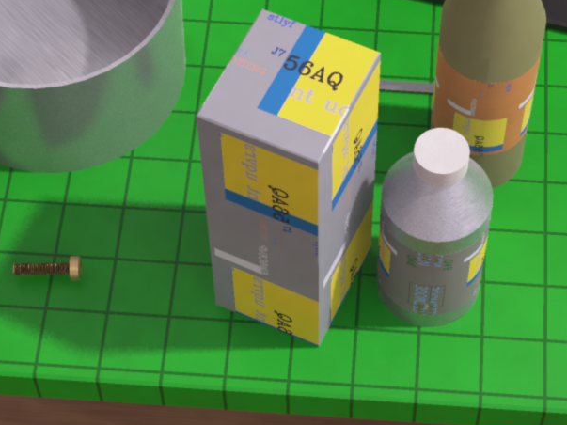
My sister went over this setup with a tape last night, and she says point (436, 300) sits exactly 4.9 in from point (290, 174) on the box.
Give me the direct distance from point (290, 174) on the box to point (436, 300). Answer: 4.9 in
